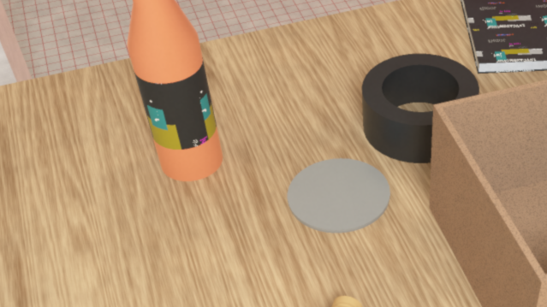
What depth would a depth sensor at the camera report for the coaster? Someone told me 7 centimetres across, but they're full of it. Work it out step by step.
Physical span: about 9.5 cm
Opposite edges: (288, 195), (389, 195)
Span in the image = 389 - 288 = 101 px
Focal length: about 830 px
Depth = focal length * physical span / span in the image = 830 * 9.5 / 101 = 78.1 cm
